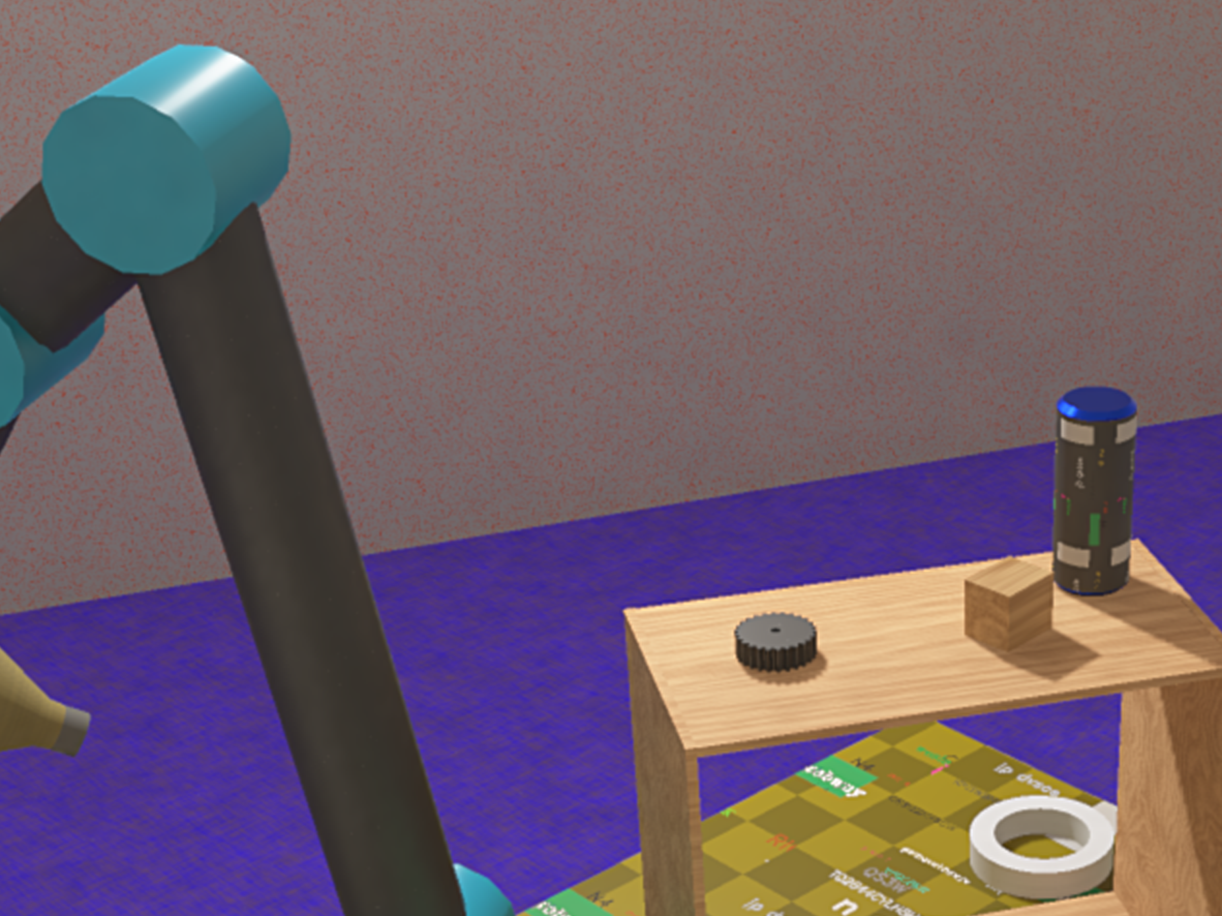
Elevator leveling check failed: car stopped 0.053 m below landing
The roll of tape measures 0.11 m across.
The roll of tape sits 1.86 m from the camera.
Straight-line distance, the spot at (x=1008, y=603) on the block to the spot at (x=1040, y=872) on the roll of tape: 0.36 m.
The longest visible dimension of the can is 0.14 m.
